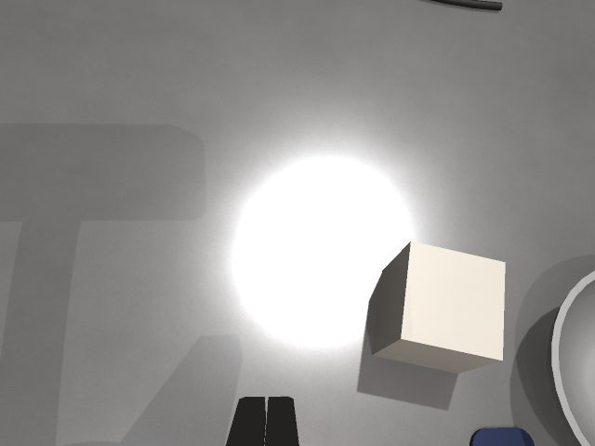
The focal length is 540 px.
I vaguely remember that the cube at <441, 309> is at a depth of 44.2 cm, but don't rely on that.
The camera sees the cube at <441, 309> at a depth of 20.1 cm.
